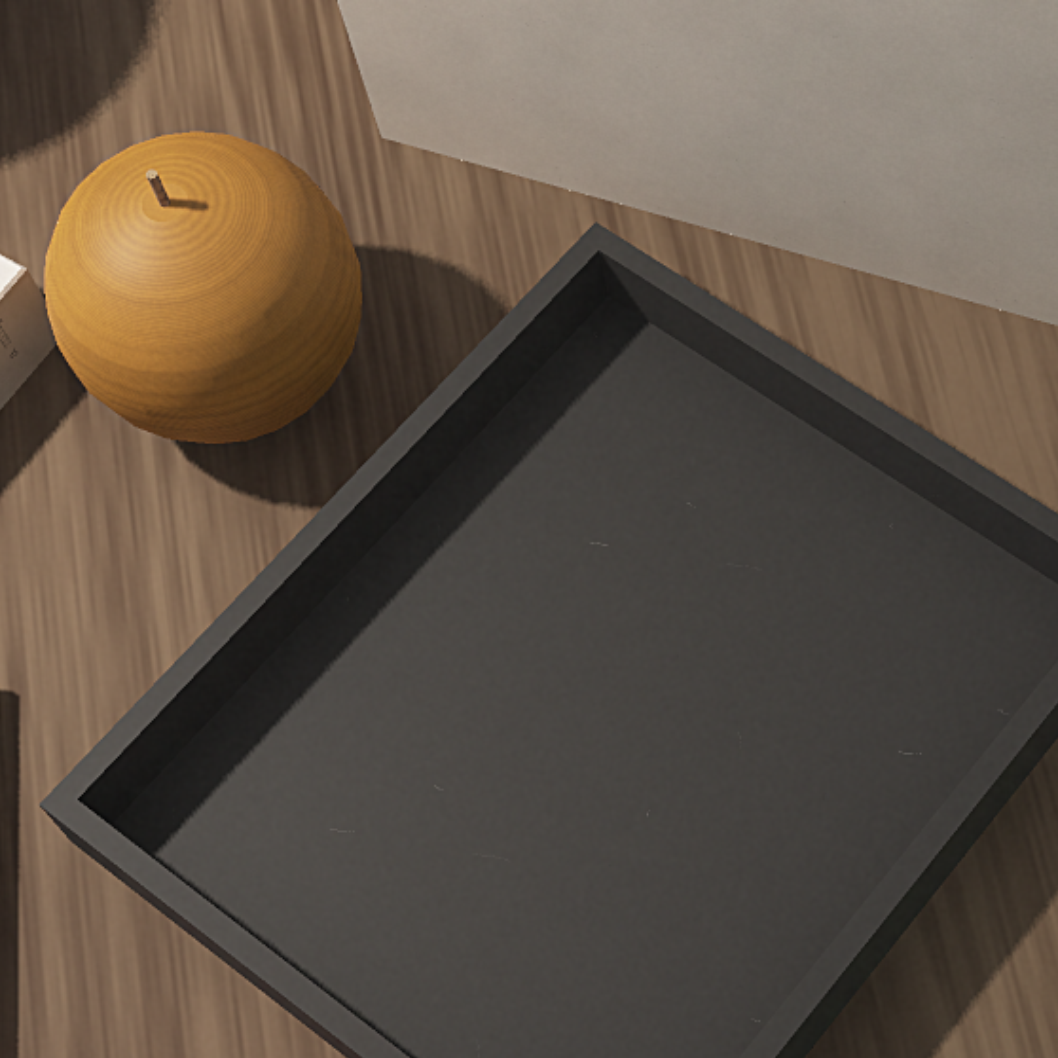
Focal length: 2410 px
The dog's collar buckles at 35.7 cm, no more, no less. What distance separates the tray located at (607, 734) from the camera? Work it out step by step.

True size ~ 16.7 cm
Edges: (340, 492), (900, 935)
Apparent size = sqrt((900 - 340)**2 + (935 - 492)**2) = 714 px
Distance = focal length * true size / apparent size = 2410 * 16.7 / 714 = 56.4 cm
